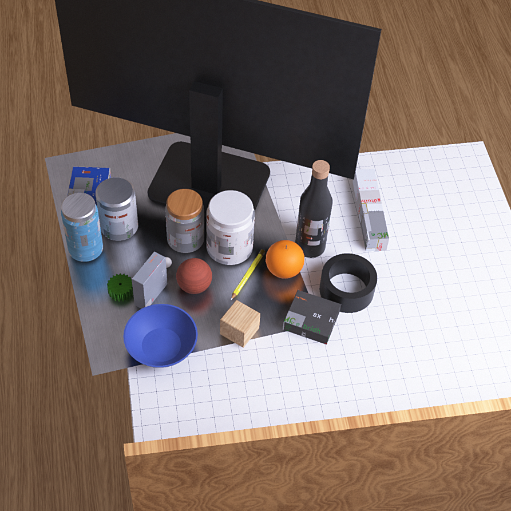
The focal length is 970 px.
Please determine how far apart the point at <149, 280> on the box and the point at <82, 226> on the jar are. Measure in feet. about 0.5 ft
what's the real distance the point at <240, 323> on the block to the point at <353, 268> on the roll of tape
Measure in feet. about 0.9 ft
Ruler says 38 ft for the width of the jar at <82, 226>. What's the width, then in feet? About 0.2 ft, going by the photo. Is 38 ft a typo?
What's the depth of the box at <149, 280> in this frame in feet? about 5.7 ft
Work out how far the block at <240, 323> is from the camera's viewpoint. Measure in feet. about 5.6 ft
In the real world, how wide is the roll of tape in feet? about 0.3 ft
